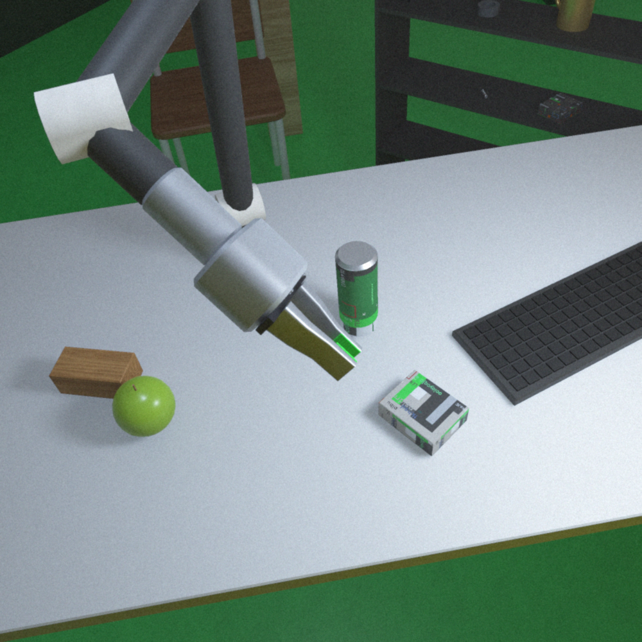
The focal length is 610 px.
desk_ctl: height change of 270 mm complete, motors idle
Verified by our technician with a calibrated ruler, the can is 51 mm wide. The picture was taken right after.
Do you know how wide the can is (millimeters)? 51 mm
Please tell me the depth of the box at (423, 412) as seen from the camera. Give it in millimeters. 717 mm
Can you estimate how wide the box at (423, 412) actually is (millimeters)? 86 mm
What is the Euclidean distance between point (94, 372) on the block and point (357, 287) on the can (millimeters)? 349 mm
